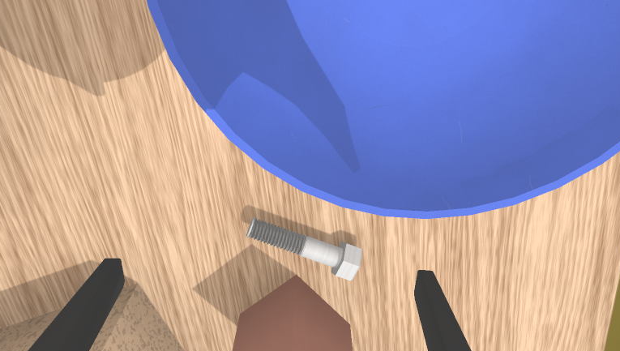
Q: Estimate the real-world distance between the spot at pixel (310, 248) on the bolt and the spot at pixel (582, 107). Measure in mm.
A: They're about 122 mm apart.
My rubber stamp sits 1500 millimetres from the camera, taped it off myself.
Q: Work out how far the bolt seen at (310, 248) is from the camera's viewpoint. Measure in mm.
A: I'd estimate 213 mm.
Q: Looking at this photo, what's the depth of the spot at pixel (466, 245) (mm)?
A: Close to 225 mm.
